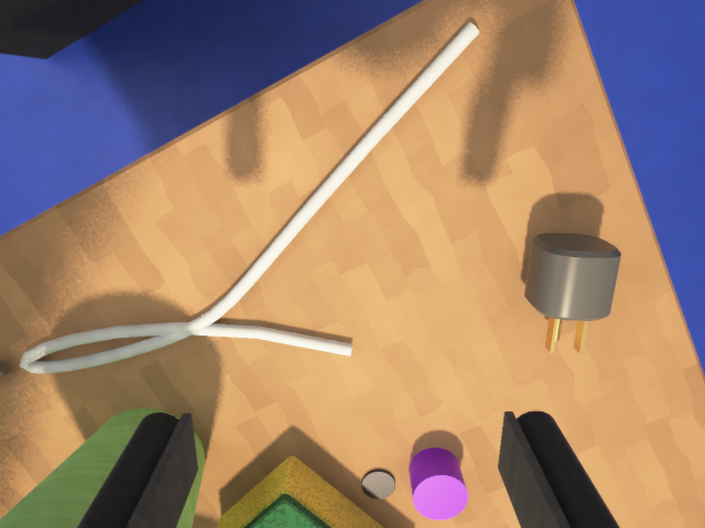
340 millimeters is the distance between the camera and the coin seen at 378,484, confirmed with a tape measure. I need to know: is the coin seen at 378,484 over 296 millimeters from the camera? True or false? true
